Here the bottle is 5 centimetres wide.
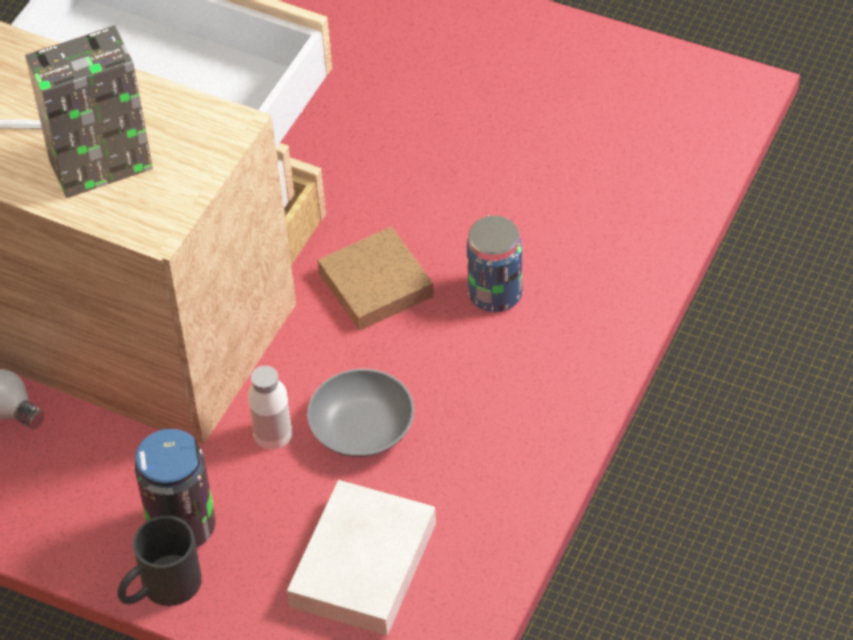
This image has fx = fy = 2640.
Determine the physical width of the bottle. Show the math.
True size = 5.0 cm (your figure)
So the width is 5.0 cm.
